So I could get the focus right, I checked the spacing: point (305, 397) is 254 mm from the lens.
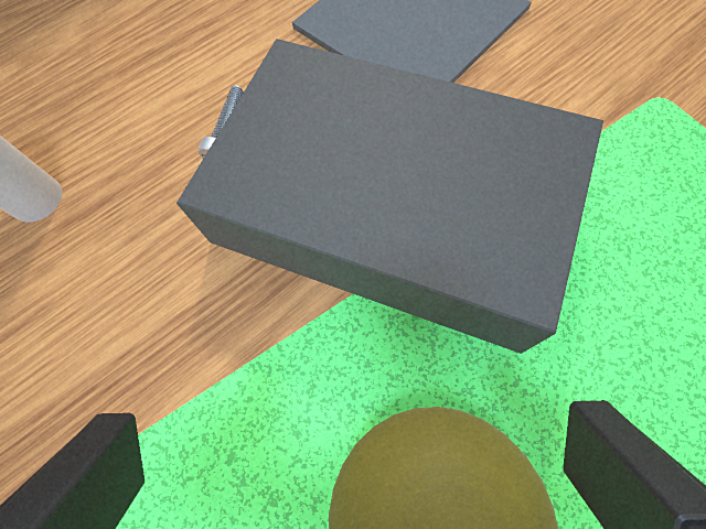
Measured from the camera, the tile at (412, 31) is 352 mm away.
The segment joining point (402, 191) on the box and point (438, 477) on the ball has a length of 145 mm.
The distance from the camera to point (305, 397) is 254 mm.
